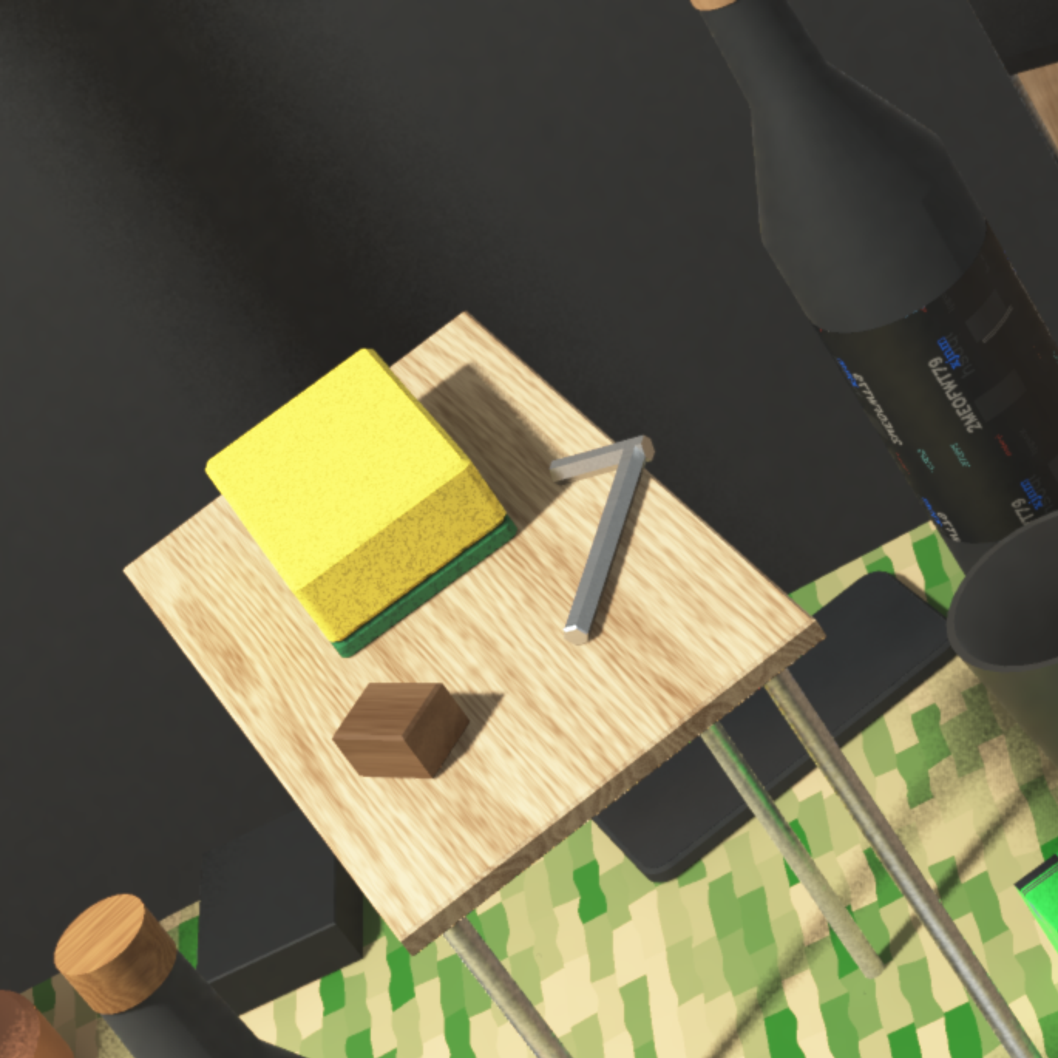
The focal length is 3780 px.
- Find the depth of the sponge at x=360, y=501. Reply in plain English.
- Measured from the camera, the sponge at x=360, y=501 is 1.111 m away.
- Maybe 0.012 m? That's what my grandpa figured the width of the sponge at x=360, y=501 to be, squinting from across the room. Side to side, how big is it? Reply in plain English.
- The width across the sponge at x=360, y=501 works out to 0.063 m.
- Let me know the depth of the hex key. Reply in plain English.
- The hex key sits 1.082 m from the camera.
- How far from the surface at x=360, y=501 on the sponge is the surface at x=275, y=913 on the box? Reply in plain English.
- The vector from the surface at x=275, y=913 on the box to the surface at x=360, y=501 on the sponge has a length of 0.465 m.
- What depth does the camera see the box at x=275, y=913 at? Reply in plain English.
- The range from the camera to the box at x=275, y=913 is 1.543 m.
